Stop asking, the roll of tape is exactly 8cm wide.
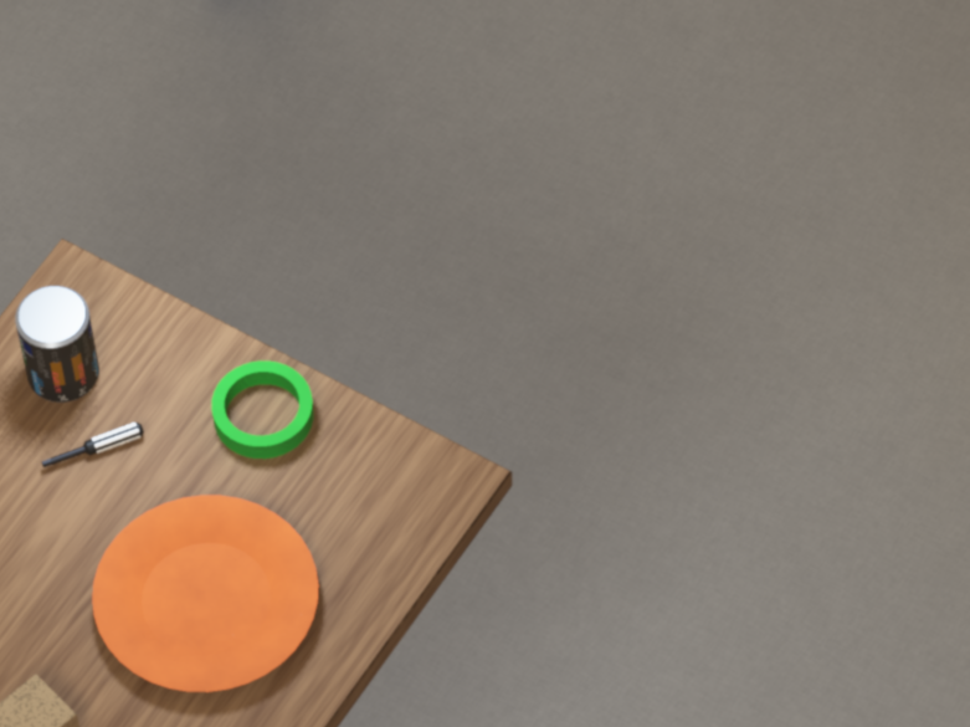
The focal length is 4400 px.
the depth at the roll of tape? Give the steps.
Actual span = 8.0 cm (given)
Endpoints: (213, 417), (312, 402)
Span in pixels = sqrt((312 - 213)**2 + (417 - 402)**2) = 100 px
Depth = focal length * actual span / span in pixels = 4400 * 8.0 / 100 = 352.0 cm
